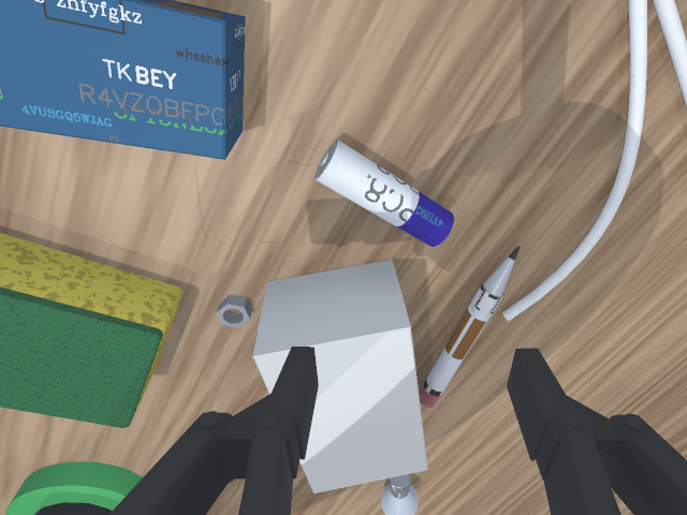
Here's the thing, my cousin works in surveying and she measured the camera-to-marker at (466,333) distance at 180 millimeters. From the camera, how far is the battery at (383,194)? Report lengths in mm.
135 millimeters.
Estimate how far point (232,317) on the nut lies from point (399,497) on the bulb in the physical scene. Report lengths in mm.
159 millimeters.
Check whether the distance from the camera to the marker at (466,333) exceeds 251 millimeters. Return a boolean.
False
